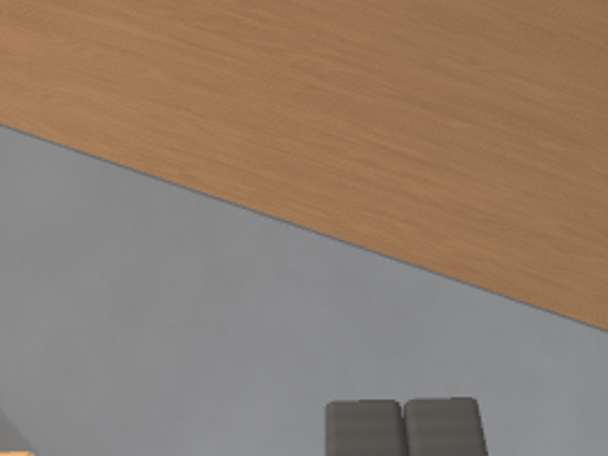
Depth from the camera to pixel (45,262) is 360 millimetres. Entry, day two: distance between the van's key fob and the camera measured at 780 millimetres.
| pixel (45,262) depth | 360 millimetres |
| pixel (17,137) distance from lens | 376 millimetres |
